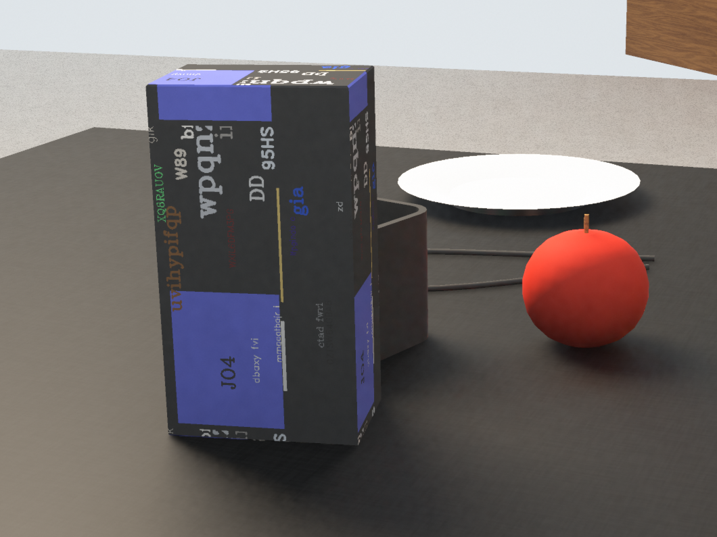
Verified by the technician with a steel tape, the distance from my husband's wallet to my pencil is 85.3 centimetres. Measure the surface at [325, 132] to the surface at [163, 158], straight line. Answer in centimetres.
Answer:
From the surface at [325, 132] to the surface at [163, 158] it is 7.7 centimetres.
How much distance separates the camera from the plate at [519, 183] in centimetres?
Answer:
In camera coordinates, the plate at [519, 183] has a depth of 117.5 centimetres.
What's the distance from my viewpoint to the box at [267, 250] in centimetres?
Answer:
Seen from the camera, the box at [267, 250] lies at a depth of 67.3 centimetres.
